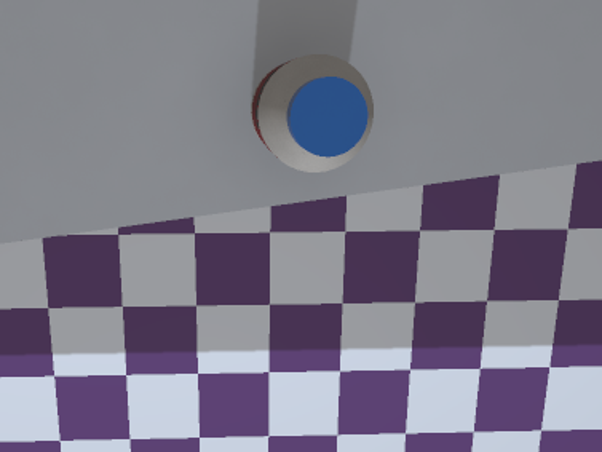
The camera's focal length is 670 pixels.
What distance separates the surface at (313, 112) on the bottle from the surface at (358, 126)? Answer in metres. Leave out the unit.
0.018
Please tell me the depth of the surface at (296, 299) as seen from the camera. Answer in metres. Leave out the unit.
0.39
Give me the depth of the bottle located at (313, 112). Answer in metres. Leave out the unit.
0.265
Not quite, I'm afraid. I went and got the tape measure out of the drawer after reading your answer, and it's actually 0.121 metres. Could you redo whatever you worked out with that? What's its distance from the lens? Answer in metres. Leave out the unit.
0.121
